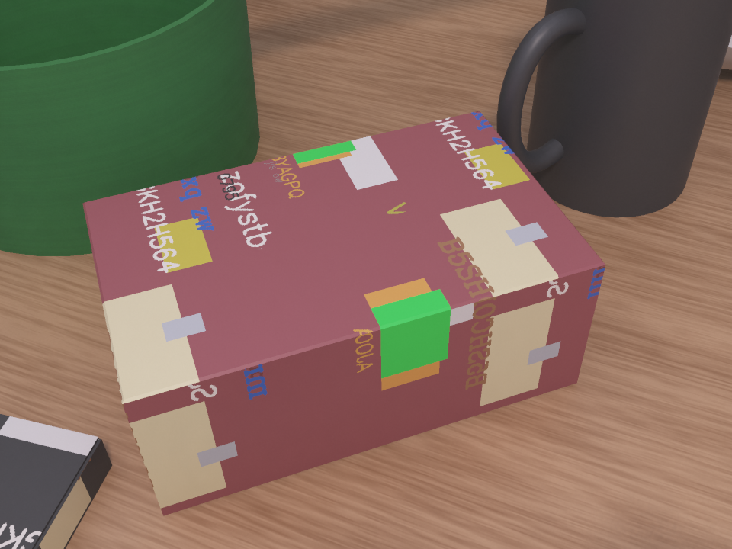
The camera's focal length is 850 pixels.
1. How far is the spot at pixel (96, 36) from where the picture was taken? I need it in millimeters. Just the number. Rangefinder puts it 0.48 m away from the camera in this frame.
480
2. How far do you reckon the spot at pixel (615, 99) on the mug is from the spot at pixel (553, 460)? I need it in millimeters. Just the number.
149
